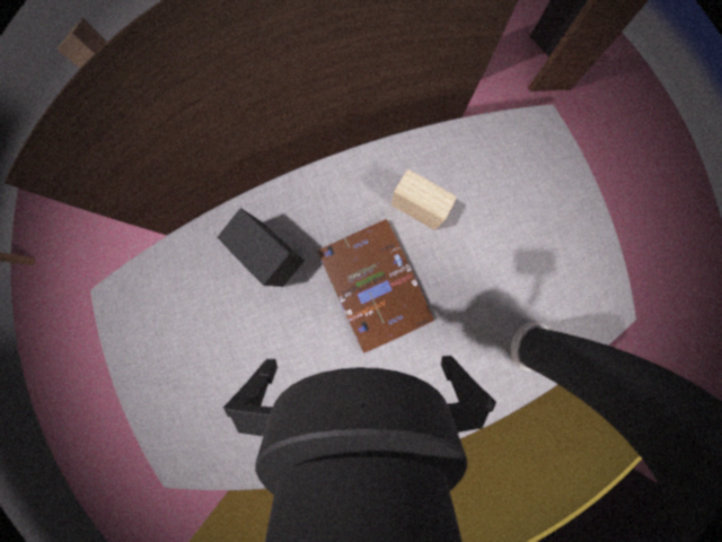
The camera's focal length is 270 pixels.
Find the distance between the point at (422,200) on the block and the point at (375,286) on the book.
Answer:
152 mm
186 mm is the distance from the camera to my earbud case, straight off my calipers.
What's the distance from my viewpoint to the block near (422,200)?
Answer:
378 mm
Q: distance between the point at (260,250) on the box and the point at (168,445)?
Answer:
550 mm
